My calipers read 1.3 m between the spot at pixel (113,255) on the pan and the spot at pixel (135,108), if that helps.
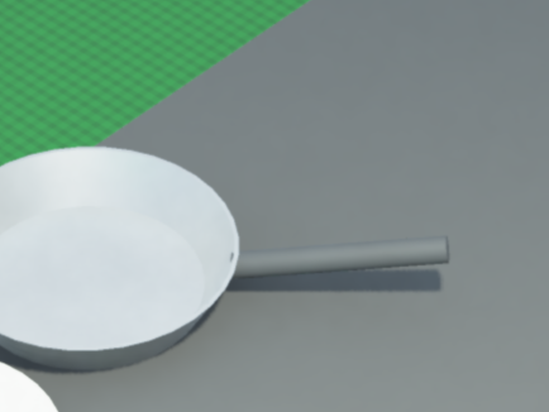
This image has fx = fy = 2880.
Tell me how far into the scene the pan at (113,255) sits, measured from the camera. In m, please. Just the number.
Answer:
2
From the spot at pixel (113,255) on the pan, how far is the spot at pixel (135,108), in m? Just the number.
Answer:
1.3
